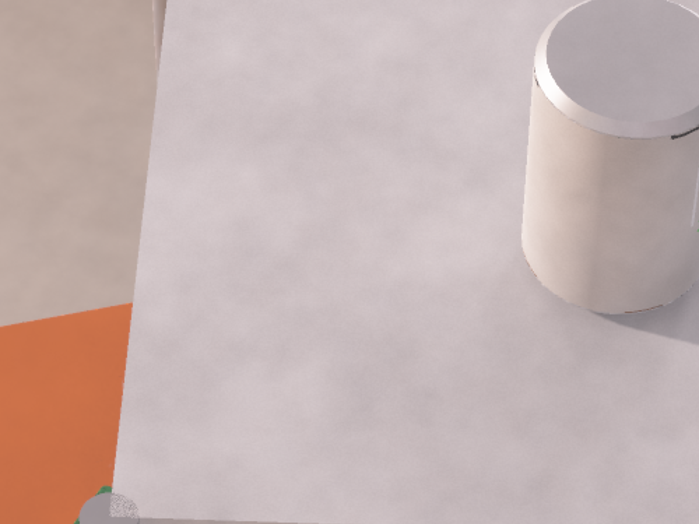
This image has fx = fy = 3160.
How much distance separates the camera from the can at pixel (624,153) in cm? 115.6 cm.
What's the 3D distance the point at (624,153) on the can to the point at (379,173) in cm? 15.2 cm.
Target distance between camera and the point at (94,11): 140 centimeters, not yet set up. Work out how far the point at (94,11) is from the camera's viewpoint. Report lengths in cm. 342.8 cm.
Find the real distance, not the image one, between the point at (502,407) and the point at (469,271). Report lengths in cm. 6.8 cm.
